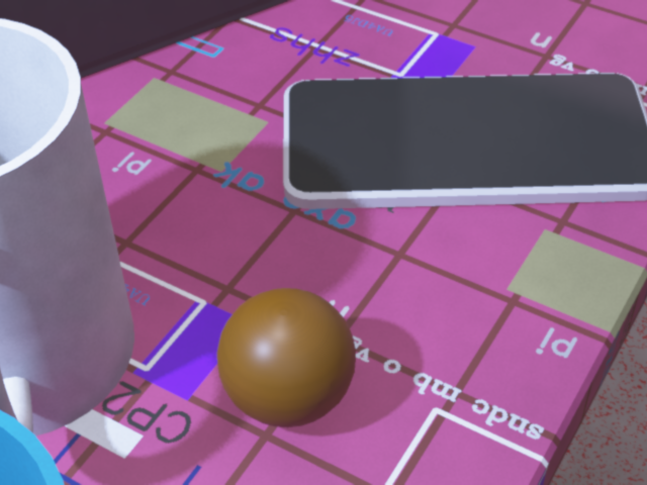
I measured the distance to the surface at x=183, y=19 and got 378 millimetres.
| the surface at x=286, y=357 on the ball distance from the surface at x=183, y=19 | 162 millimetres |
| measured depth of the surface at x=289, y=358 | 257 millimetres |
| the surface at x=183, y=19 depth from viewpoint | 378 millimetres |
